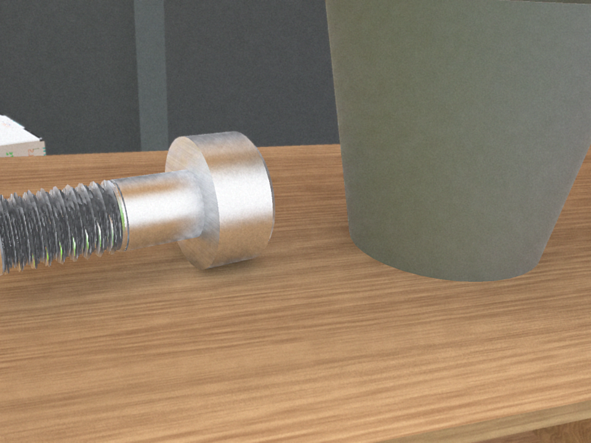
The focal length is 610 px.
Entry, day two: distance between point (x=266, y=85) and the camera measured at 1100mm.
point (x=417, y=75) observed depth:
134mm.
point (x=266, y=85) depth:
1100mm.
